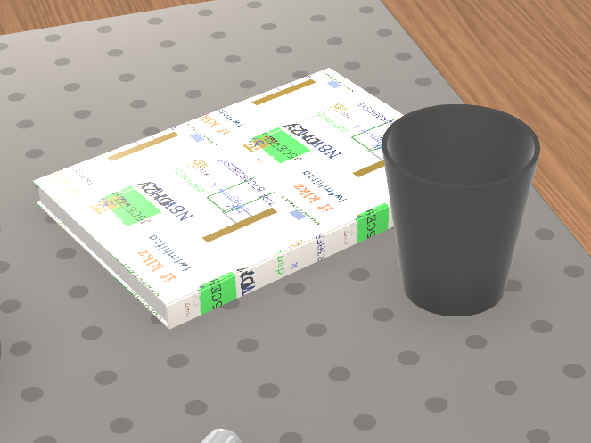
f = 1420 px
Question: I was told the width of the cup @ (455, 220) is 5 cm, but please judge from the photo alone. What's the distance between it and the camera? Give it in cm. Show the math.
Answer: Physical size ≈ 7.5 cm
Opposite edges: (389, 192), (520, 225)
Size in the image = √((520 - 389)² + (225 - 192)²) = 135 px
Distance = focal length · physical size / size in the image = 1420 · 7.5 / 135 = 78.9 cm
